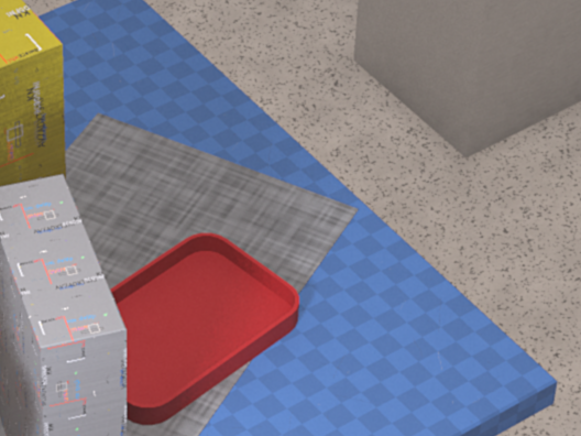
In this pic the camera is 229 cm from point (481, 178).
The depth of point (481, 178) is 229 cm.
